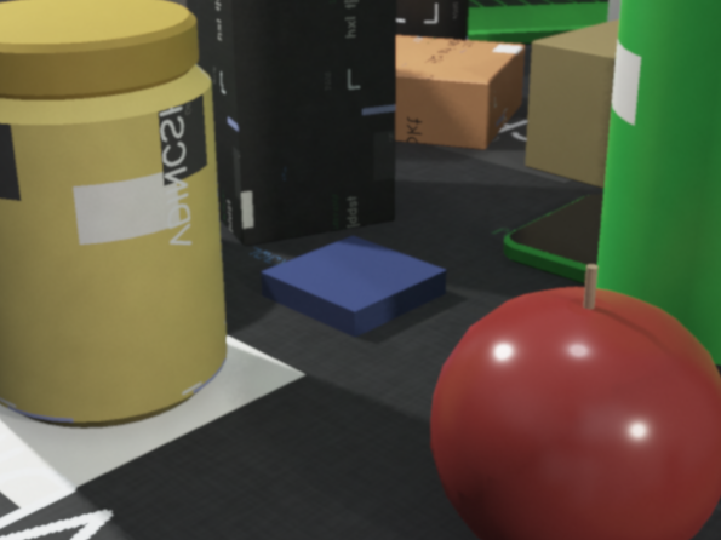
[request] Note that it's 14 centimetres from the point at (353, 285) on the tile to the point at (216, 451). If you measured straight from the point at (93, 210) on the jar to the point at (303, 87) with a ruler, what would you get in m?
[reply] around 0.226 meters
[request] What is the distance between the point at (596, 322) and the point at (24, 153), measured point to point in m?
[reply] around 0.213 meters
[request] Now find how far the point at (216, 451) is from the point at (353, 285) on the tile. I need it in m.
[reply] 0.14 meters
